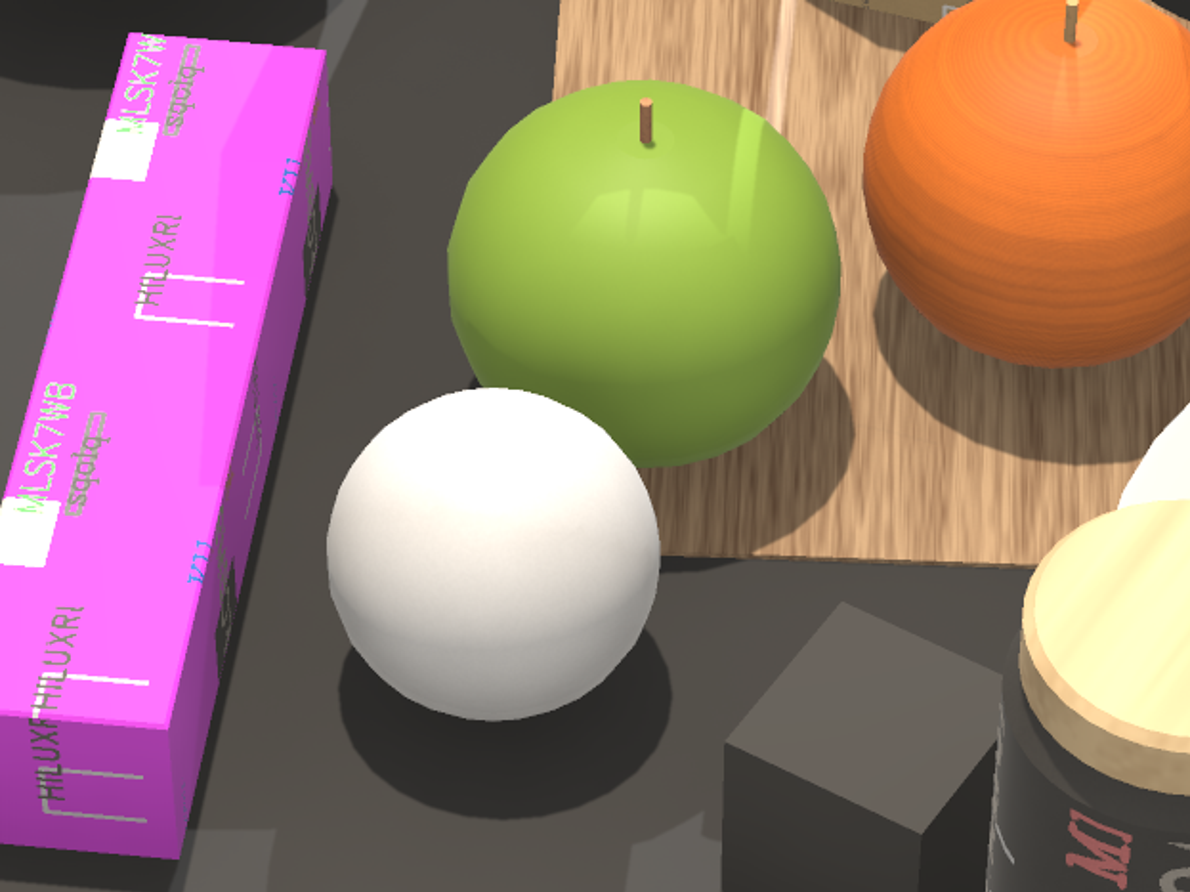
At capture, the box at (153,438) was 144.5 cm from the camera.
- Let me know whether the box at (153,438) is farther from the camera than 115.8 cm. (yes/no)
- Yes.
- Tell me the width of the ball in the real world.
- 8.4 cm.
